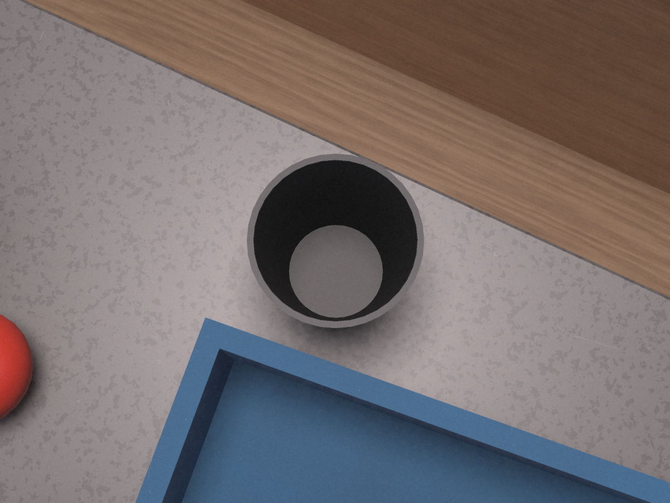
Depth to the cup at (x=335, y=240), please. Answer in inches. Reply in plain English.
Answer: The cup at (x=335, y=240) is at a depth of 22.6 in.
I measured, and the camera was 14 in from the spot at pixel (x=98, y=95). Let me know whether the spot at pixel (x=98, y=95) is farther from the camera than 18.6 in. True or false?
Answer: False
